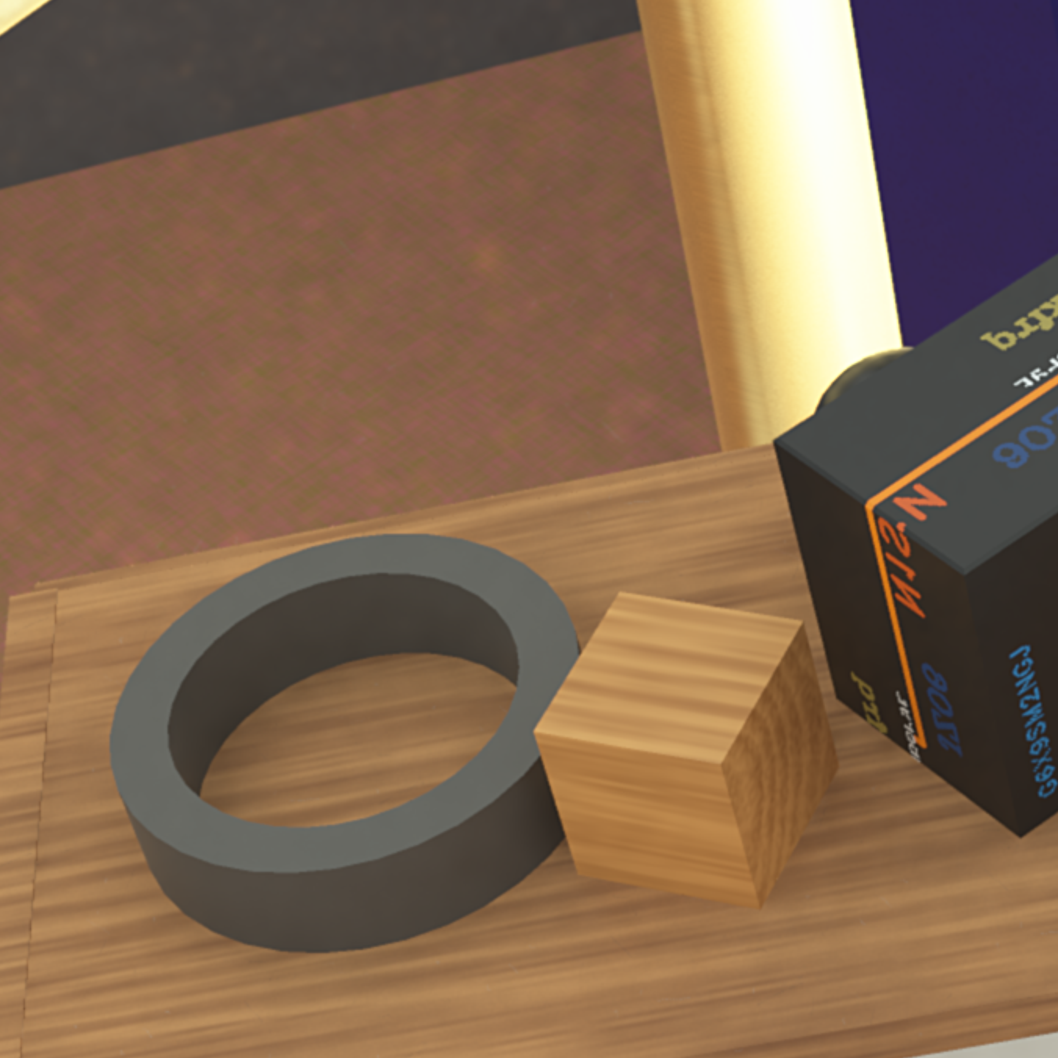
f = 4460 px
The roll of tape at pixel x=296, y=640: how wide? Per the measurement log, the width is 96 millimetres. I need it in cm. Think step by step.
Actual span = 9.6 cm (as stated)
No estimate is needed, so the answer is 9.6 cm.
